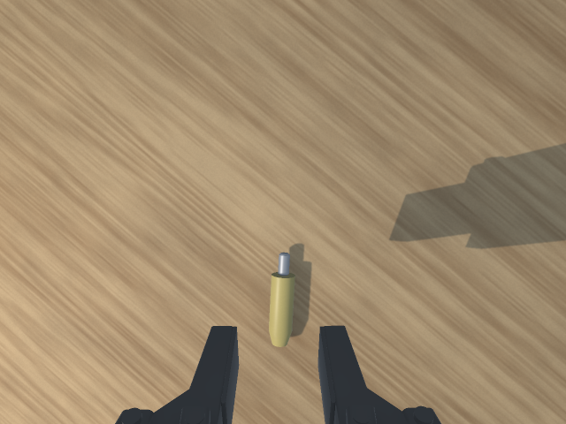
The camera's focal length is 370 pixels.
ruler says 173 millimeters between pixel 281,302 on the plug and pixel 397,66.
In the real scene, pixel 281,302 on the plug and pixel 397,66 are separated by 173 millimeters, point to point.
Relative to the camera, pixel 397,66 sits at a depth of 244 millimeters.
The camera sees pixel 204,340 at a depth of 275 millimeters.
